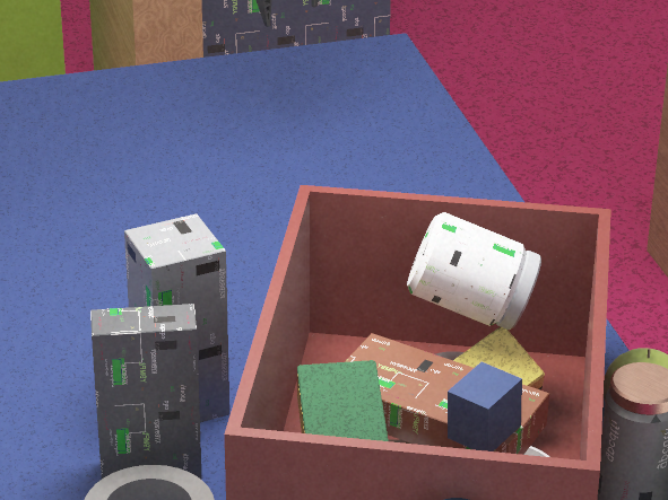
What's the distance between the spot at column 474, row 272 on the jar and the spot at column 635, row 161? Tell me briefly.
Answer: Close to 219 cm.
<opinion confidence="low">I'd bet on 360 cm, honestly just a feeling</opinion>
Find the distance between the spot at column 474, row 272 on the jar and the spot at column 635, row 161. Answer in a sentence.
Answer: It's about 219 cm.
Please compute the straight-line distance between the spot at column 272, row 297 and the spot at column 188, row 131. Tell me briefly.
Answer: About 64 cm apart.
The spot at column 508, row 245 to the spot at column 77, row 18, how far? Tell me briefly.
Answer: approx 279 cm
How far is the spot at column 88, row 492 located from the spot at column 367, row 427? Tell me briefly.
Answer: 26 cm or so.
